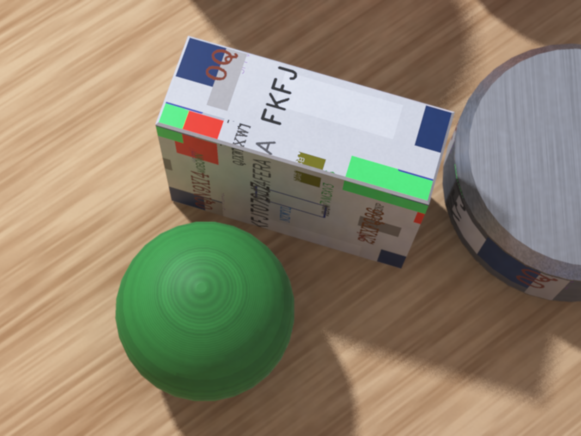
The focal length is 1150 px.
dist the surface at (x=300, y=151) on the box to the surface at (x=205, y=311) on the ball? 5.5 cm
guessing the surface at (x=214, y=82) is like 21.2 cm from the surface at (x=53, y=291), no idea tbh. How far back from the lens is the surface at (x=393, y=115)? 34.4 cm
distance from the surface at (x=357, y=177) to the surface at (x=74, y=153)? 12.3 cm
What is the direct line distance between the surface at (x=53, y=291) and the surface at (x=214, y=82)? 10.2 cm
